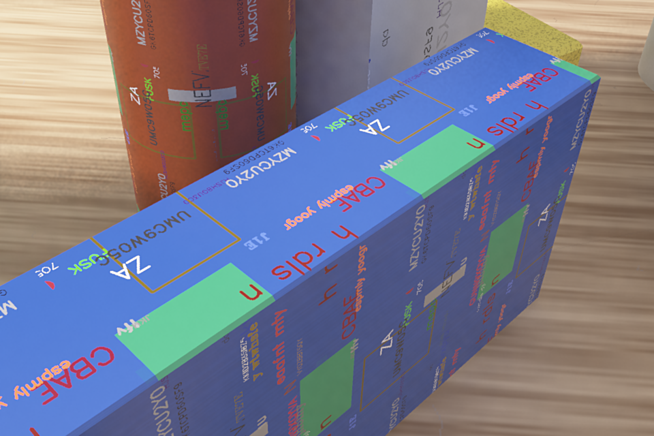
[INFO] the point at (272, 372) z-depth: 15.4 cm.
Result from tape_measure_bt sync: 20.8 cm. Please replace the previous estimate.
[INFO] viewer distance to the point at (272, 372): 20.8 cm.
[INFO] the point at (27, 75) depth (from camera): 48.7 cm.
